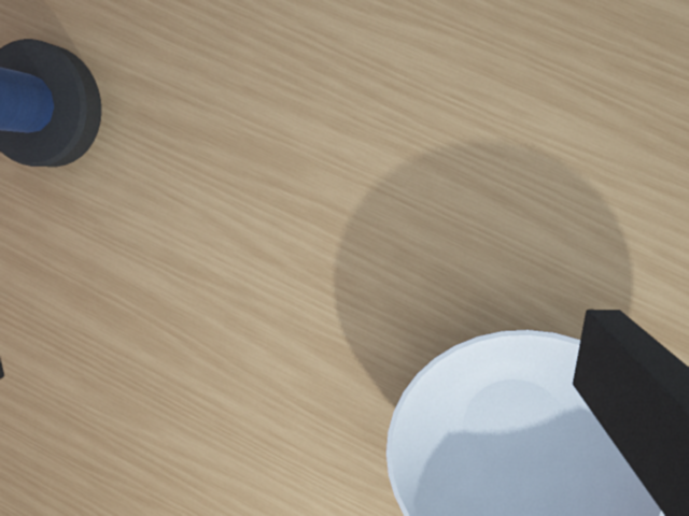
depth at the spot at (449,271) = 37 cm.
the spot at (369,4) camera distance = 35 cm.
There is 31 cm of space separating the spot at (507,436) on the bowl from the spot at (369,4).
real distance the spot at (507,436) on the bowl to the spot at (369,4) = 31 cm.
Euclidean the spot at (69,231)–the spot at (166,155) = 10 cm.
